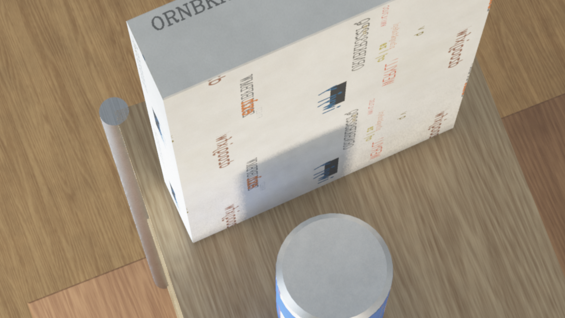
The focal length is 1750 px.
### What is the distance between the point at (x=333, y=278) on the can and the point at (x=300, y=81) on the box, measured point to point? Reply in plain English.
Estimated: 6.4 in.

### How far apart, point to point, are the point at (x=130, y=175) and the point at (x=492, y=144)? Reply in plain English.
Around 11.7 in, point to point.

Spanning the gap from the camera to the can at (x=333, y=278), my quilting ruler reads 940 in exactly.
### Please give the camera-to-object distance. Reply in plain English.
Roughly 43.2 in. The 940 in figure must have the wrong number or unit.

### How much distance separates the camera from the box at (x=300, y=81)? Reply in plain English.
Somewhere near 39 in.

